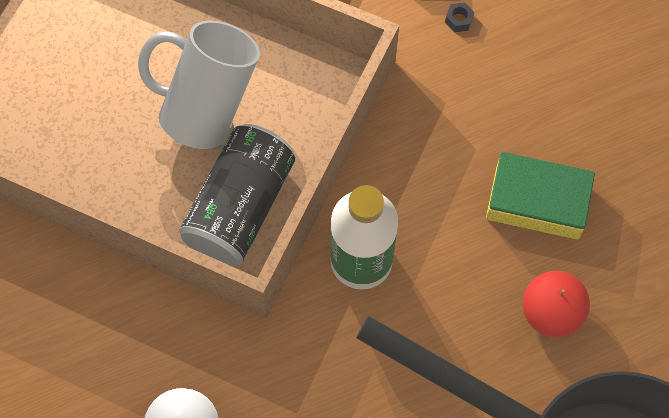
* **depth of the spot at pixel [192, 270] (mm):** 1209
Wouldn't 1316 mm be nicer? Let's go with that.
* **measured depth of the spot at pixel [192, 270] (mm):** 1209
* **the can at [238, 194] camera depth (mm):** 1217
